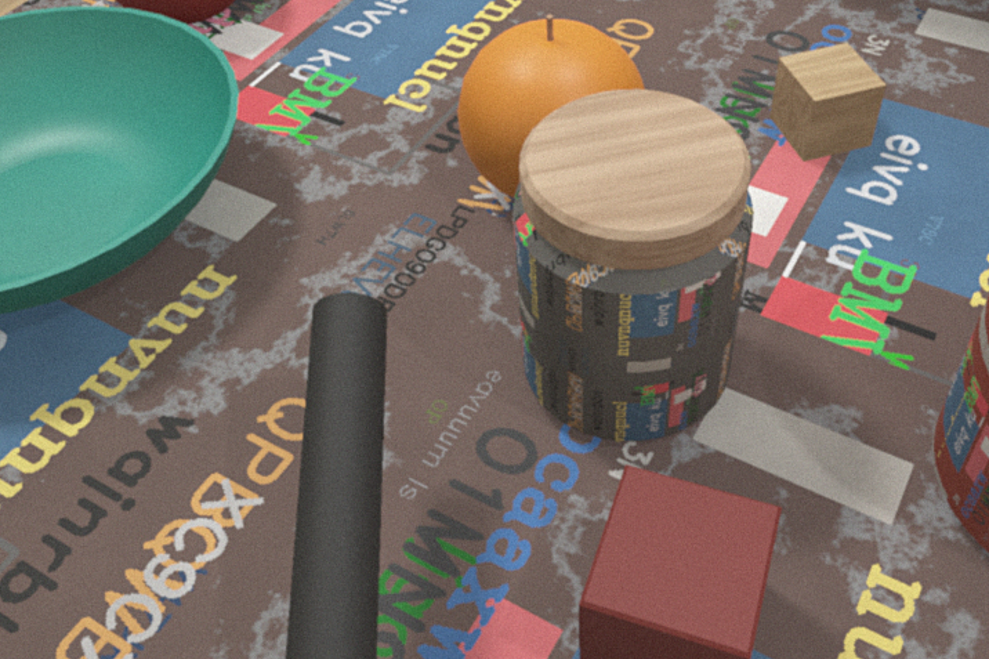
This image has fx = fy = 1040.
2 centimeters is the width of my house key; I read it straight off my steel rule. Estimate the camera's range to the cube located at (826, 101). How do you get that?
Actual size ≈ 5.0 cm
Endpoints: (770, 114), (884, 89)
Size in the image = √((884 − 770)² + (114 − 89)²) = 117 px
Depth = focal length × actual size / size in the image = 1040 × 5.0 / 117 = 44.4 cm
